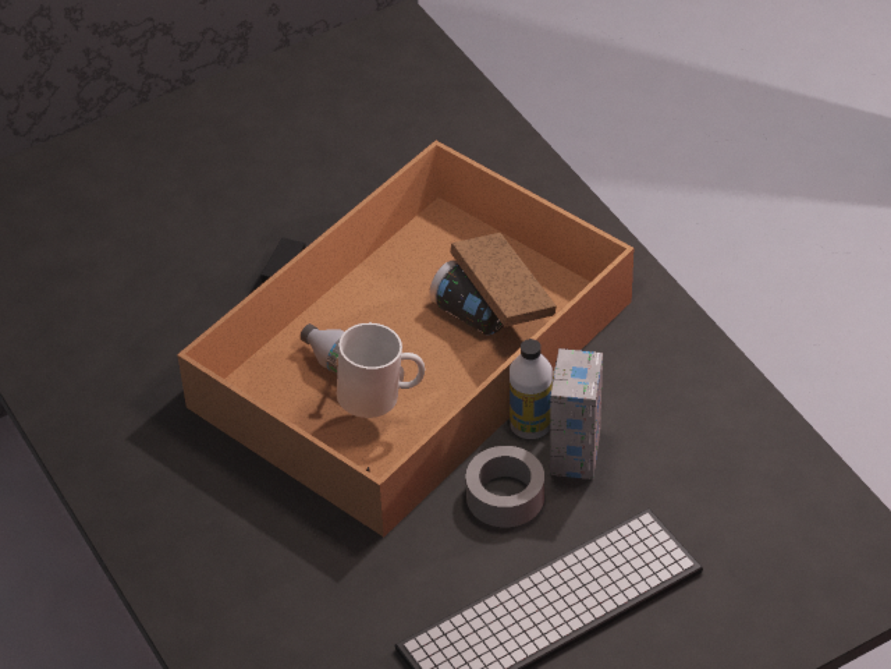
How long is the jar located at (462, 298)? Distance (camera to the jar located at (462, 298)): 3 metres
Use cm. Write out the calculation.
Distance ≈ 300.0 cm (given)
Edges: (437, 272), (483, 334)
Span in pixels = √((483 − 437)² + (334 − 272)²) = 77 px
Focal length ≈ 2260 px
Real span = distance × span in pixels / focal length = 300.0 × 77 / 2260 = 10.2 cm
